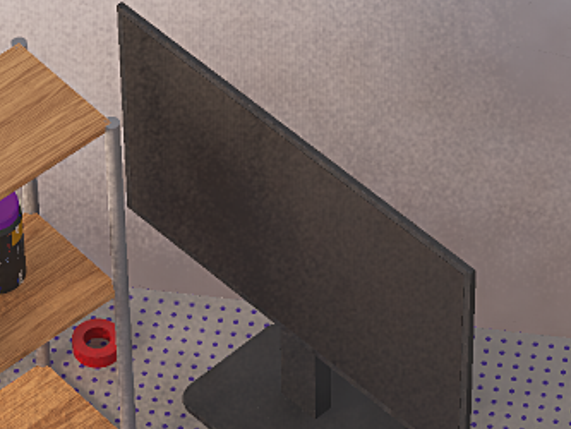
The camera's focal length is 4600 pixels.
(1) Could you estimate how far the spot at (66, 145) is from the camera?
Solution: Around 475 cm.
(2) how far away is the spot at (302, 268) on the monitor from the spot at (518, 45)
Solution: Around 53 cm.
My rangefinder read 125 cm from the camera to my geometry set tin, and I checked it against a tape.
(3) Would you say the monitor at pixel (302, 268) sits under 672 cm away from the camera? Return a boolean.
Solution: True
